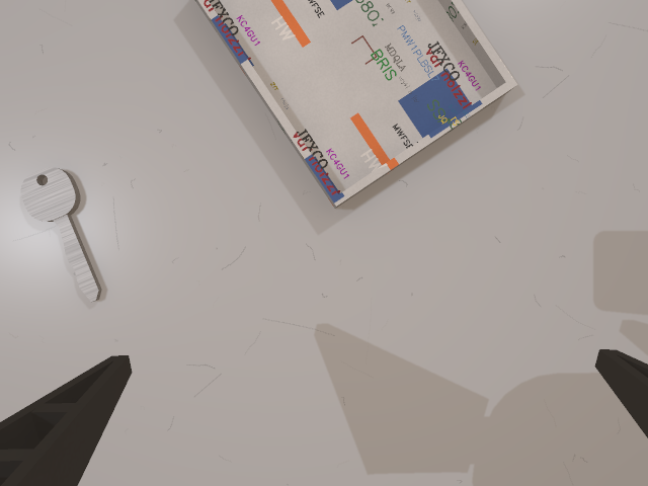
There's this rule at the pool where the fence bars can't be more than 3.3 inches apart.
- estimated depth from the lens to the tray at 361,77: 6.5 inches
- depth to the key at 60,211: 6.4 inches
